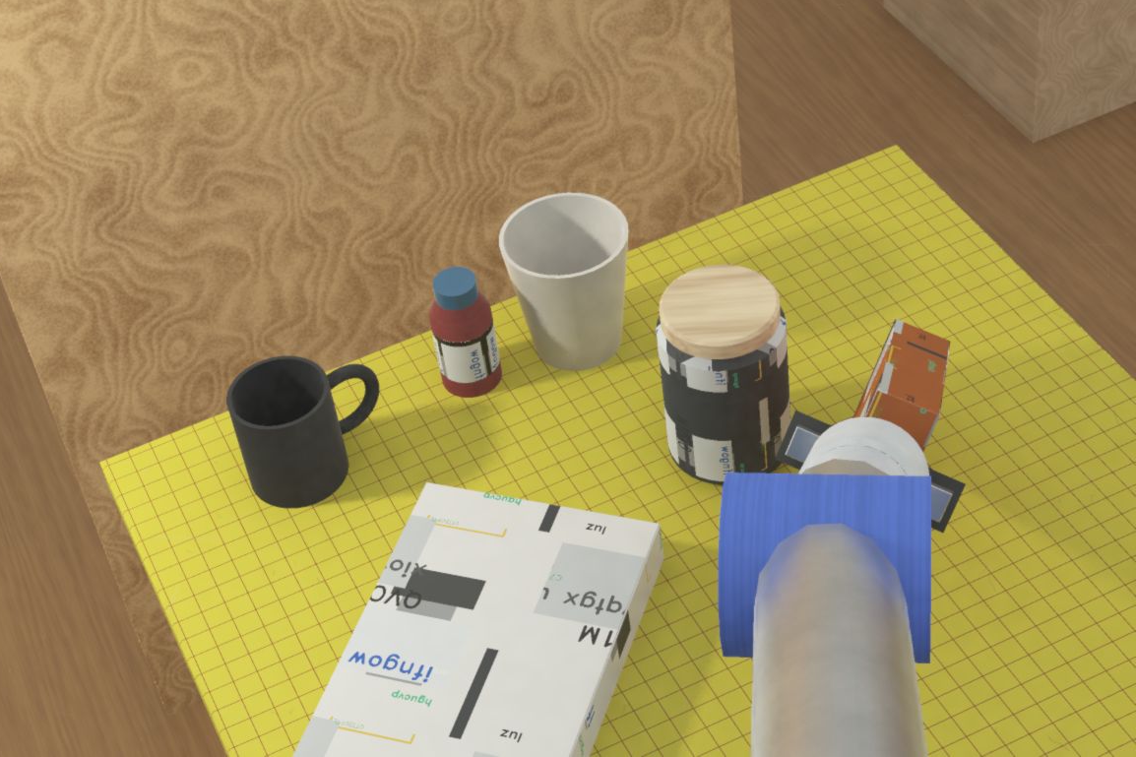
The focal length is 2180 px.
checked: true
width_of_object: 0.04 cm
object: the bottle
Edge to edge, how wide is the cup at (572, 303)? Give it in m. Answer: 0.08 m
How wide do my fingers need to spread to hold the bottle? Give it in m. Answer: Roughly 0.04 m. The 0.04 cm figure must have the wrong number or unit.
